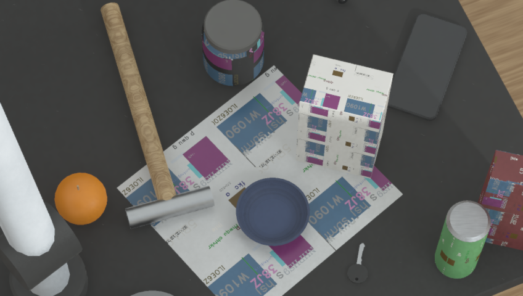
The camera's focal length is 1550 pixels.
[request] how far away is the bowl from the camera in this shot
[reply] 197 centimetres
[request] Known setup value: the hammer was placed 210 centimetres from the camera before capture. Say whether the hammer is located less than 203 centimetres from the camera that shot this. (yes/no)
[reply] No
